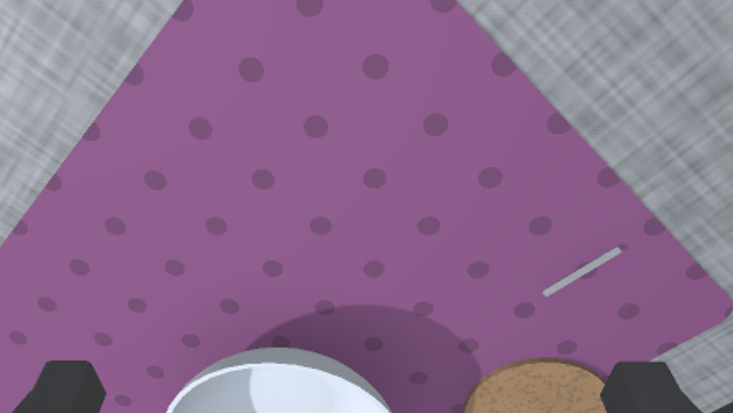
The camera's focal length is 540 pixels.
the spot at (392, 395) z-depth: 35.8 centimetres
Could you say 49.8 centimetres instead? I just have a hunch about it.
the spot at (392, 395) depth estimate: 35.8 centimetres
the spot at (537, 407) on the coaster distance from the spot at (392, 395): 9.1 centimetres
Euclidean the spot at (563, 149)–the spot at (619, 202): 4.4 centimetres
